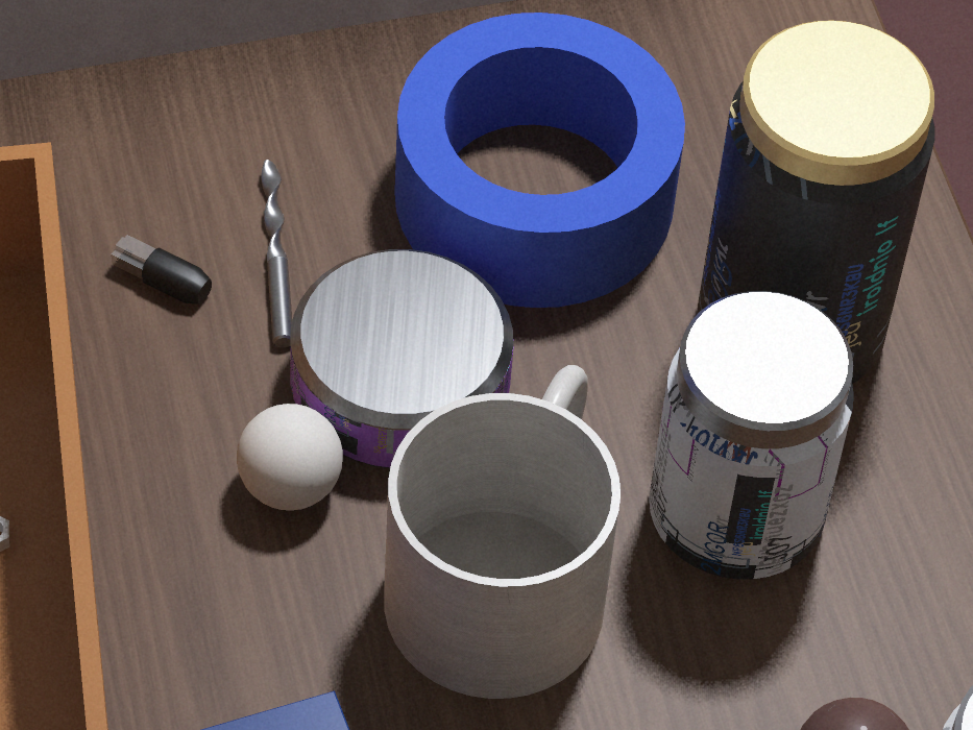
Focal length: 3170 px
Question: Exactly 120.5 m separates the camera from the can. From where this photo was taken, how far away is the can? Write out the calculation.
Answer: 120.5 m can't be right, so I'll go by the picture.
Actual span ~ 8.6 cm
Edge pixels: (302, 405), (489, 285)
Apparent span = sqrt((489 - 302)**2 + (405 - 285)**2) = 222 px
Depth = focal length * actual span / apparent span = 3170 * 8.6 / 222 = 122.8 cm
